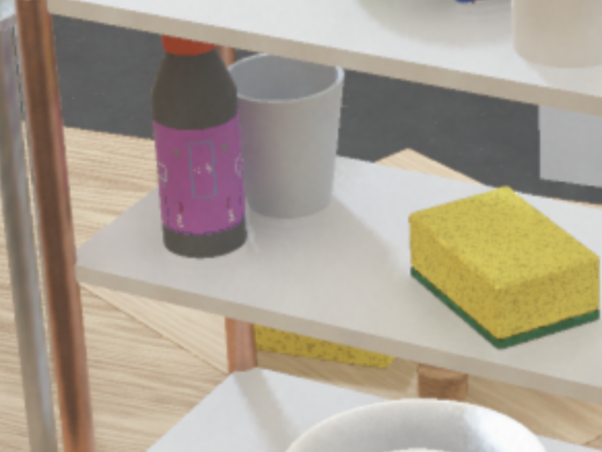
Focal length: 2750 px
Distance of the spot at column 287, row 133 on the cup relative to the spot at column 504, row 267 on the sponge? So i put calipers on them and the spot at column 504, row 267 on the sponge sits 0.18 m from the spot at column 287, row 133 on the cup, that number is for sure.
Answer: 0.18 m
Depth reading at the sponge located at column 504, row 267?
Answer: 1.46 m
